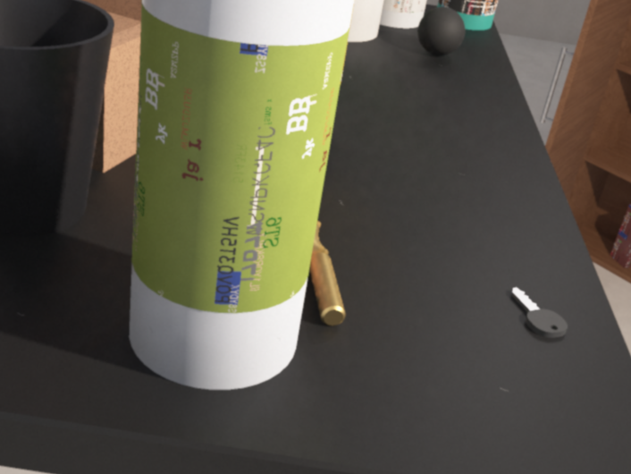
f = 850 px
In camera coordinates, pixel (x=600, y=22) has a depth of 70.2 inches.
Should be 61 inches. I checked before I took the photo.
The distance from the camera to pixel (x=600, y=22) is 61 inches.
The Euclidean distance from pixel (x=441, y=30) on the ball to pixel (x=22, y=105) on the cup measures 15.8 inches.
